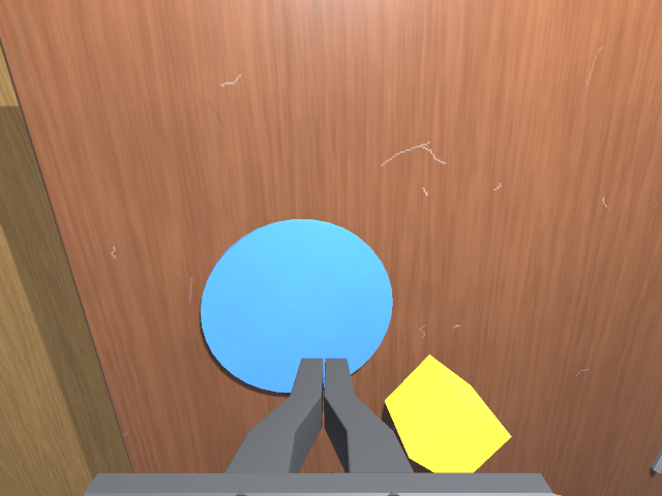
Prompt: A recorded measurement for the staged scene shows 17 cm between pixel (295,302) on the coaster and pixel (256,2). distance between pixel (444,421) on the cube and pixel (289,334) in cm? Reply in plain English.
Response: 11.5 cm

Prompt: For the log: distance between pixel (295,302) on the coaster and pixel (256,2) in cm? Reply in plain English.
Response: Straight line: 17 cm.

